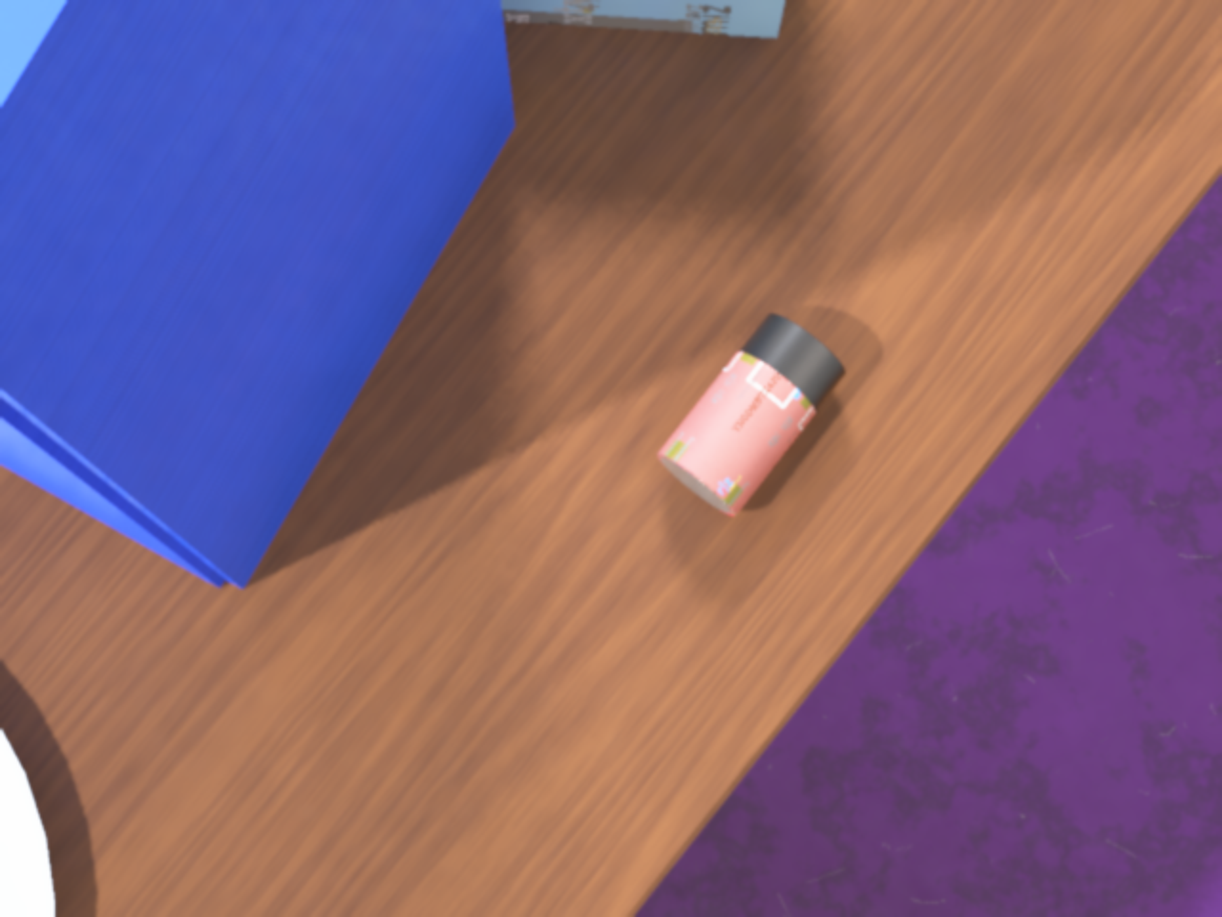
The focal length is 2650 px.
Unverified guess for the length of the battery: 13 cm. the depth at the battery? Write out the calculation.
True size ≈ 6.4 cm
Edges: (692, 490), (812, 336)
Apparent size = √((812 - 692)² + (490 - 336)²) = 195 px
Depth = focal length × true size / apparent size = 2650 × 6.4 / 195 = 87.0 cm
